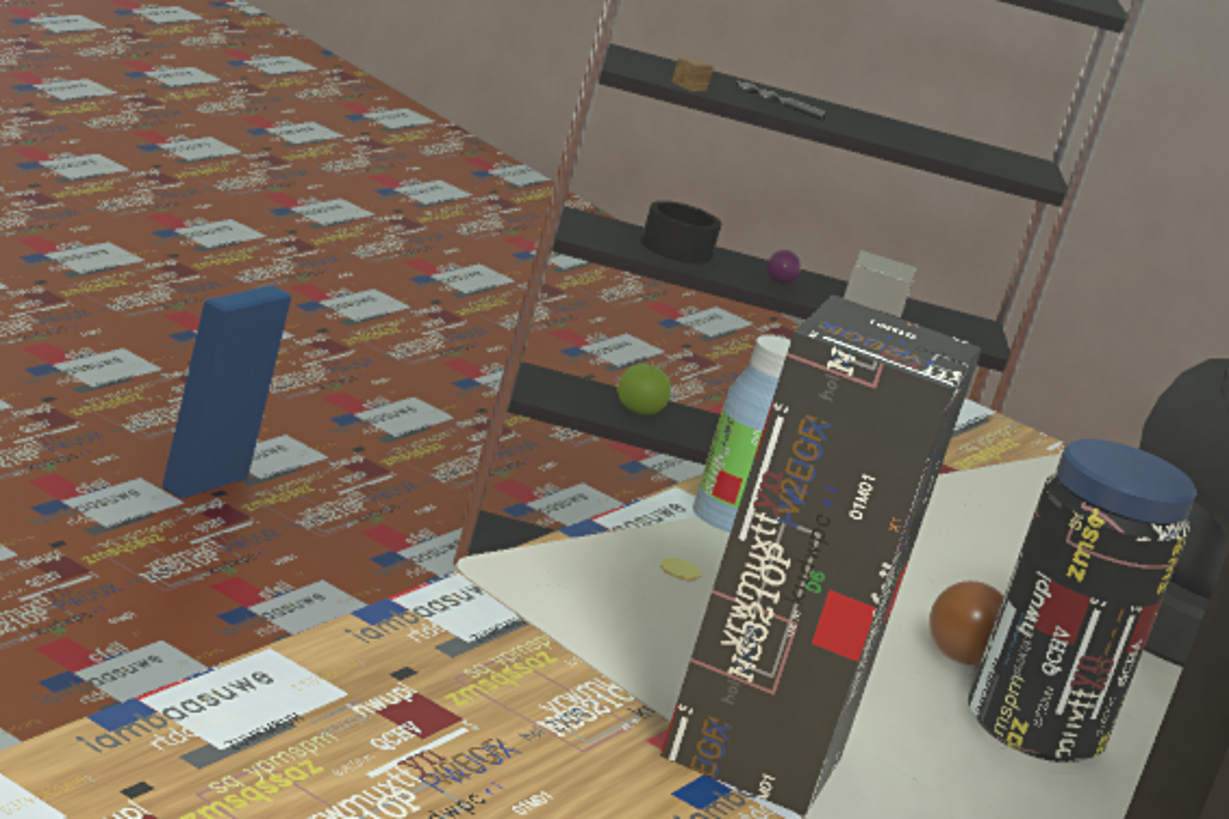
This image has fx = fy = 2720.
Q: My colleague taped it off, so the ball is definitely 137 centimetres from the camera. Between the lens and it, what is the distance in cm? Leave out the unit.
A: 137
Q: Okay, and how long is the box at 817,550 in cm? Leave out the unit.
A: 22
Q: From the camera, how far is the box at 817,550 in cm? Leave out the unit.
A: 117
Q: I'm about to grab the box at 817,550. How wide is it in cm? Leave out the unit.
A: 8
